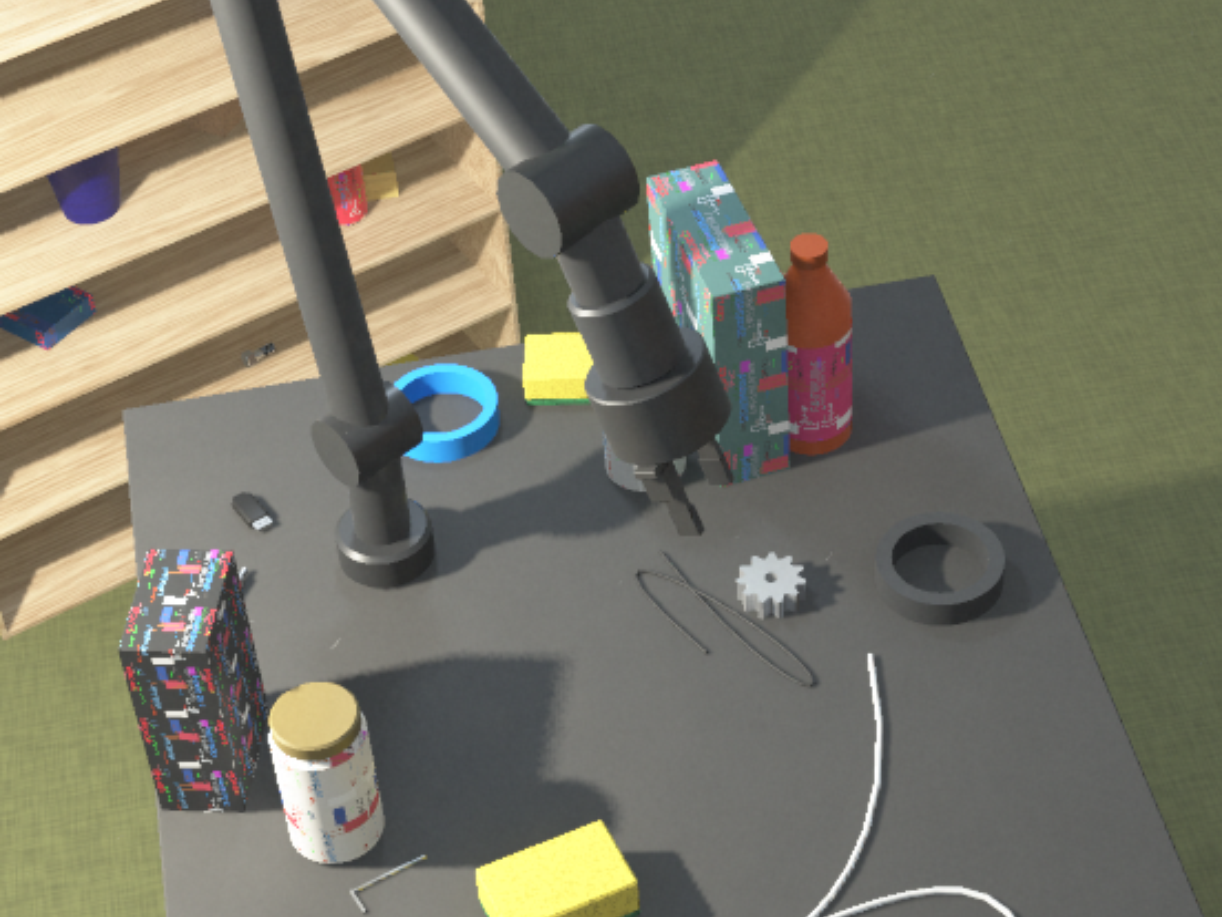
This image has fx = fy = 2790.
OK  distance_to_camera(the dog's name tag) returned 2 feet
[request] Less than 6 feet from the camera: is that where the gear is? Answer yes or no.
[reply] no
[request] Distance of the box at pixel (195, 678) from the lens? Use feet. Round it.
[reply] 6 feet
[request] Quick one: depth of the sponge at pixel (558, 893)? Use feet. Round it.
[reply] 6 feet
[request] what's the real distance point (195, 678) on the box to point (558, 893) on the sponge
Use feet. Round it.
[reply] 1 foot
